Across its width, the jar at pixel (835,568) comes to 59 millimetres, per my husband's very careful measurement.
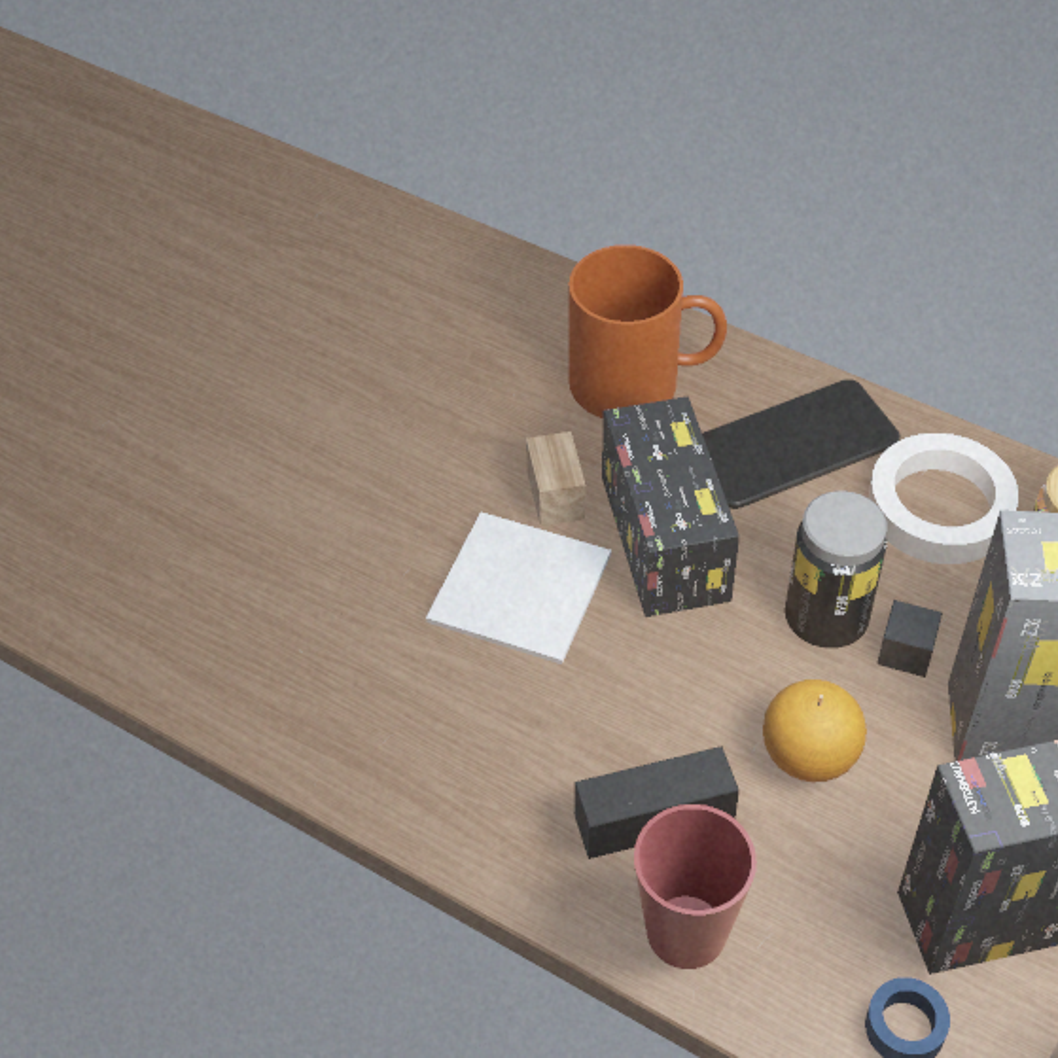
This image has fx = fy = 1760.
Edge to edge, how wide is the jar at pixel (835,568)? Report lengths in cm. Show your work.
Physical size ≈ 5.9 cm (from the question)
No estimate is needed, so the answer is 5.9 cm.
